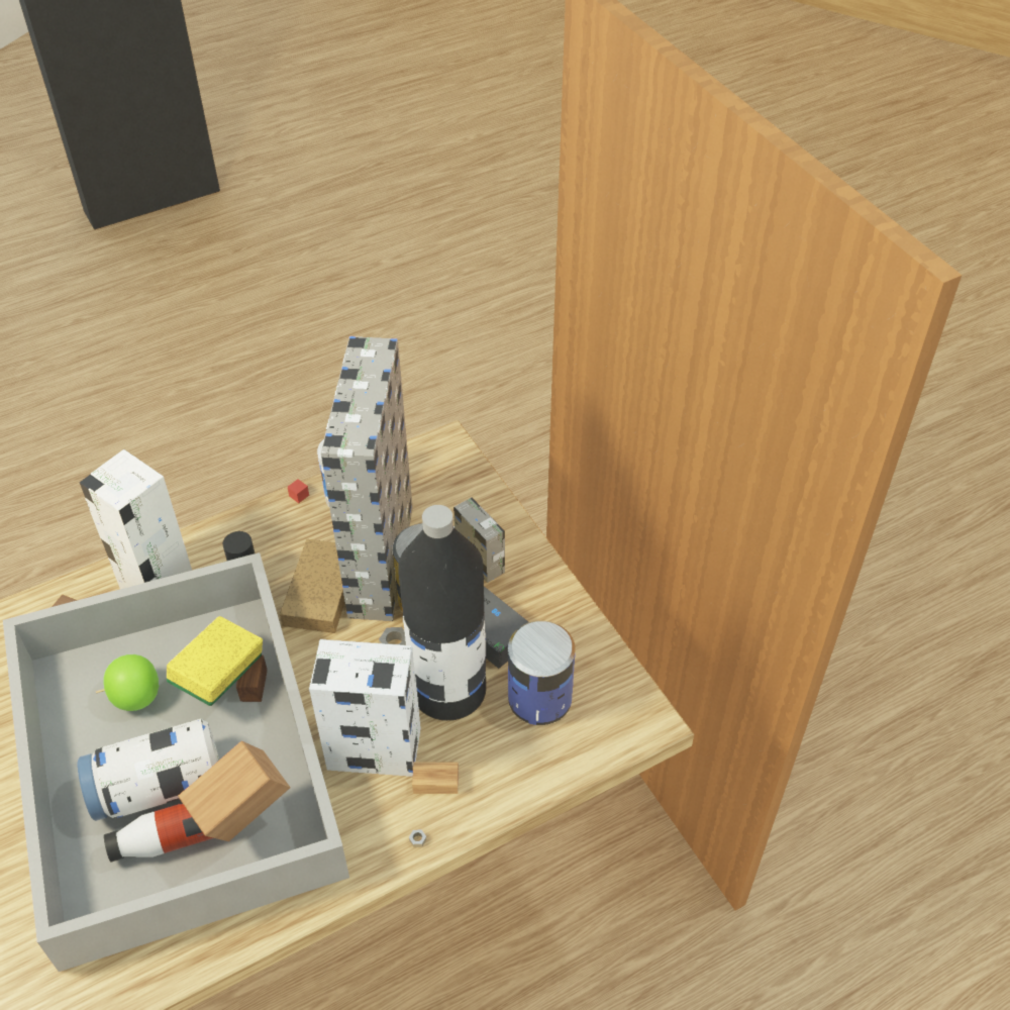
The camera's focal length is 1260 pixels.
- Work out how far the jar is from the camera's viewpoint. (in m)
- 1.32 meters
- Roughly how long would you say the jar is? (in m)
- 0.14 meters
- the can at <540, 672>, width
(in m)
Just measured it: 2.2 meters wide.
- 2.2 meters can't be right. It looks like about 0.07 meters.
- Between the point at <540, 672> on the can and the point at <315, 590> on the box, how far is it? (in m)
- 0.33 meters
